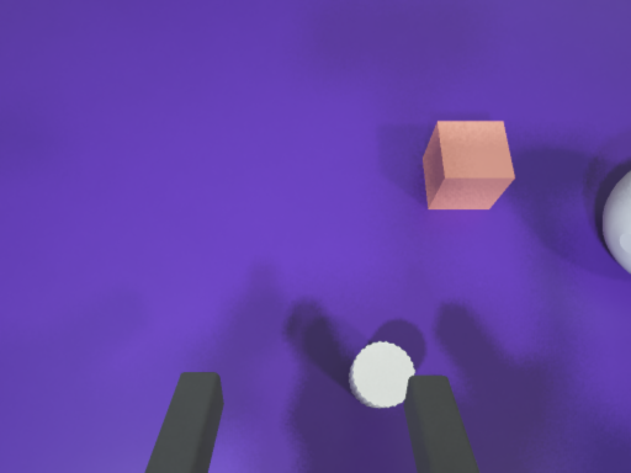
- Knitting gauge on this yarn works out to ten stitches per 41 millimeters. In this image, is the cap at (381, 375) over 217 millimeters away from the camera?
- no
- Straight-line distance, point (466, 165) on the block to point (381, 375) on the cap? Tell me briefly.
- It's about 96 millimeters.
